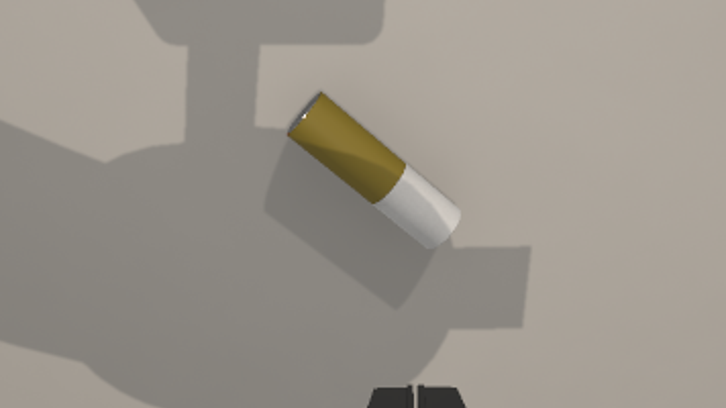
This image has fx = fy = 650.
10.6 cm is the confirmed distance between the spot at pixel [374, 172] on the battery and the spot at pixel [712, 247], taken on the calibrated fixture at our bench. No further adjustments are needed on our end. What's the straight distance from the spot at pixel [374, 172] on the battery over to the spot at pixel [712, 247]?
10.6 cm
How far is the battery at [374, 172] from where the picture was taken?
approximately 16.8 cm
